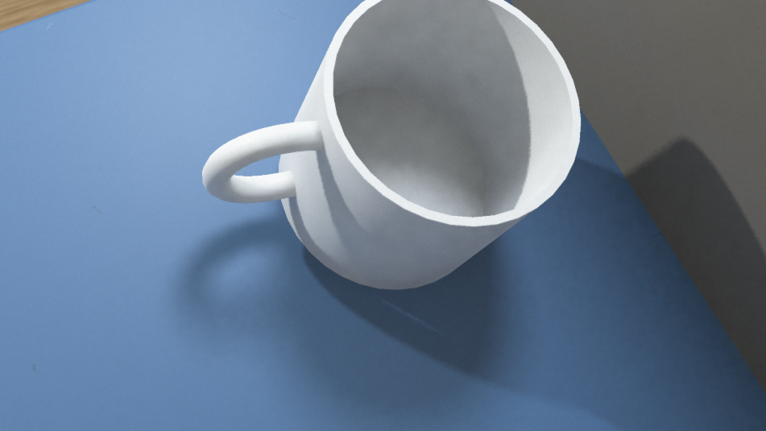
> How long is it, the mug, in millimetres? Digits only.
118
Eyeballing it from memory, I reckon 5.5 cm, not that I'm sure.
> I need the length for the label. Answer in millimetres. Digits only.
118
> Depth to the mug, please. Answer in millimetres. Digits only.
387
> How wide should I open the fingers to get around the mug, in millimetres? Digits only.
81
